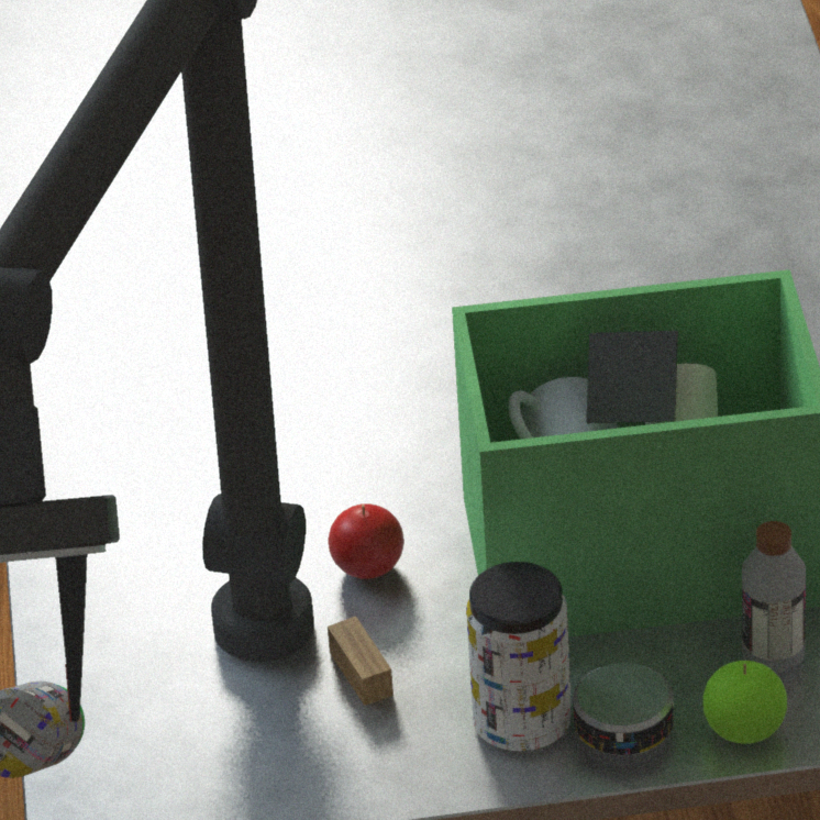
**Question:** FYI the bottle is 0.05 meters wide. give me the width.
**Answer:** From what you told me, 0.05 meters.

